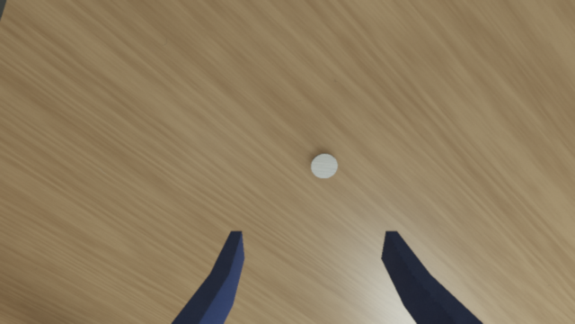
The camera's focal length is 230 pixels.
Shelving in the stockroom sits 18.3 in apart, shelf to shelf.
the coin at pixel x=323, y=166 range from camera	6.8 in
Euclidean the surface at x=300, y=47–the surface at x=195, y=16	2.6 in
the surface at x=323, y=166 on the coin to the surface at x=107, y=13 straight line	6.7 in
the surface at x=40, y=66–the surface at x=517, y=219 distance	14.4 in
